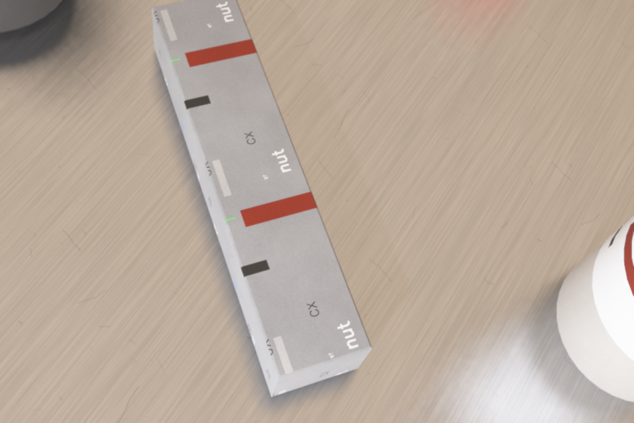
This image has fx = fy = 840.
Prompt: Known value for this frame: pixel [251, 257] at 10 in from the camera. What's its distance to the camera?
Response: 10 in.

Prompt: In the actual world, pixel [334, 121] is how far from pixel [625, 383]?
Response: About 5.3 in.

